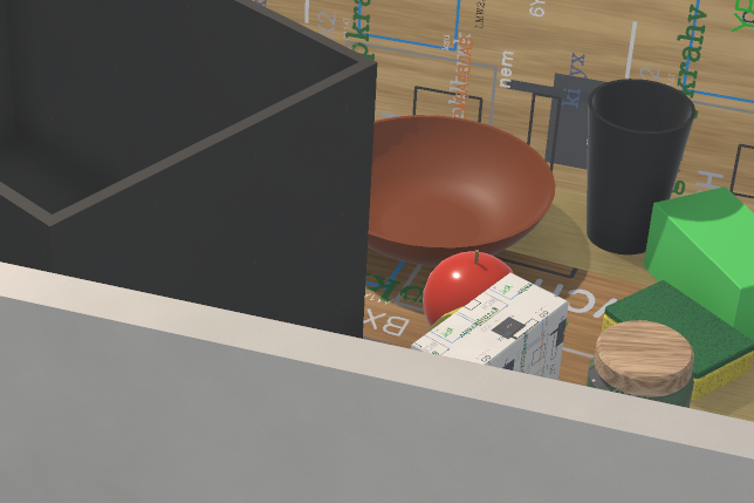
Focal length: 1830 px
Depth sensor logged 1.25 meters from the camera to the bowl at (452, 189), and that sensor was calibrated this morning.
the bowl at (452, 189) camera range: 1.25 meters.
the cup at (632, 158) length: 0.11 meters.
